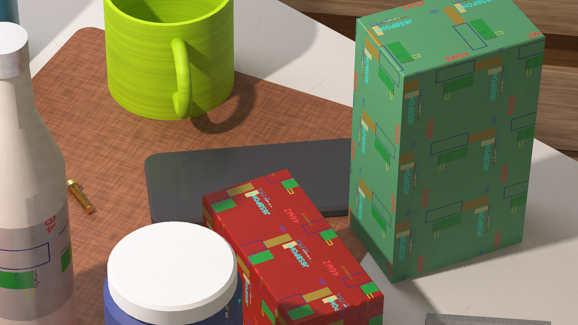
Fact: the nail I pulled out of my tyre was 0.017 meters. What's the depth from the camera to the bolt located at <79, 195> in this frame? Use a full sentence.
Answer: The distance between the lens and the bolt located at <79, 195> is 1.39 meters.
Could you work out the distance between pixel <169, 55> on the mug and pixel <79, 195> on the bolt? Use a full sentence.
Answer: The distance from pixel <169, 55> on the mug to pixel <79, 195> on the bolt is 0.12 meters.
